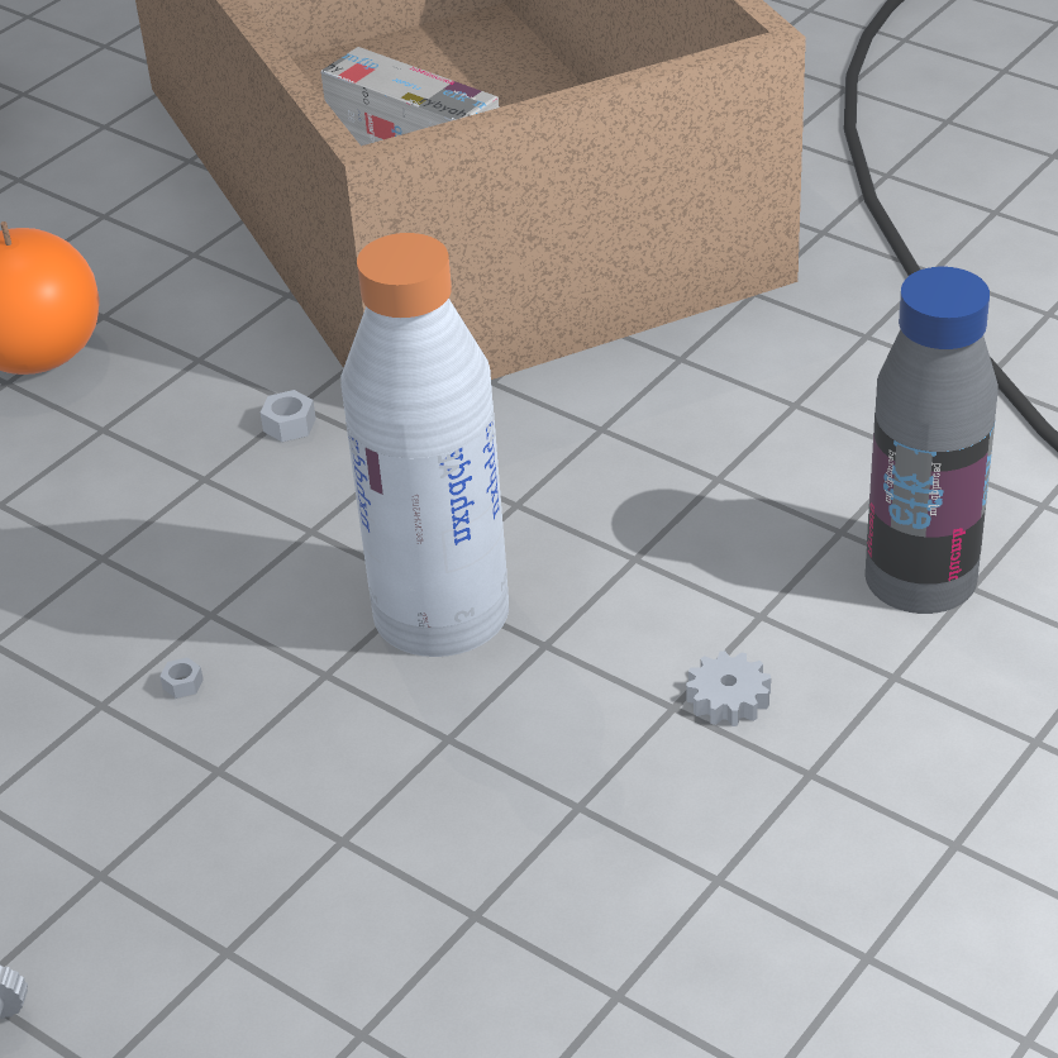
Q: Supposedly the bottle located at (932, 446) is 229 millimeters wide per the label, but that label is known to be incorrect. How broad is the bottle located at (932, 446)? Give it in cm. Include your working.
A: Depth ≈ 79.4 cm
Edge pixels: (873, 434), (990, 445)
Size in pixels = √((990 − 873)² + (445 − 434)²) = 118 px
Focal length ≈ 2260 px
True size = depth × size in pixels ÷ focal length = 79.4 × 118 ÷ 2260 = 4.1 cm
